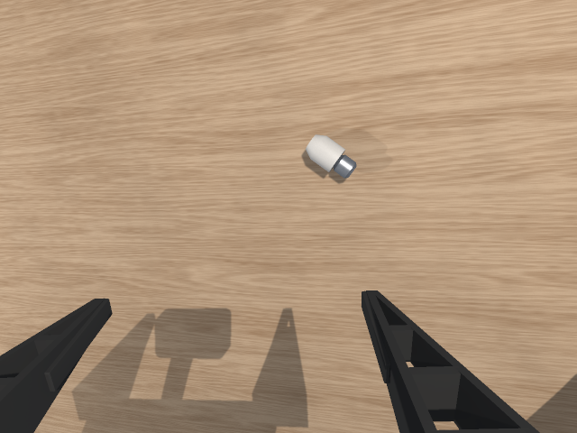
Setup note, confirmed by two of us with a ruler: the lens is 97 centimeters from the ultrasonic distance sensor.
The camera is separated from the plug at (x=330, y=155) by 28.2 centimeters.
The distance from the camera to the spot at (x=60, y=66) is 34.5 centimeters.
